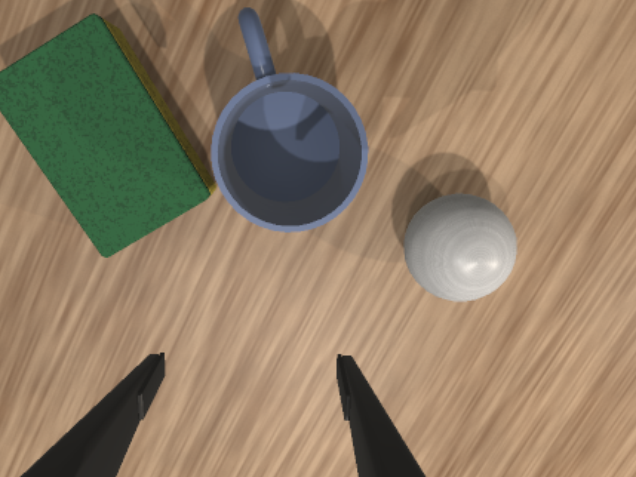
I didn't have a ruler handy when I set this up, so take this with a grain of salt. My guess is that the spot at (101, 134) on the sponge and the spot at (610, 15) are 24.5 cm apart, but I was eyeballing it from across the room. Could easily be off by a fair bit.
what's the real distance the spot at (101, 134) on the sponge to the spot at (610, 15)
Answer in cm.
Roughly 30.5 cm
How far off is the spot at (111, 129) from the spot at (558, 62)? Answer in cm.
Roughly 26.6 cm
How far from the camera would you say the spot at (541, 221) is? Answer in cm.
Roughly 33.7 cm
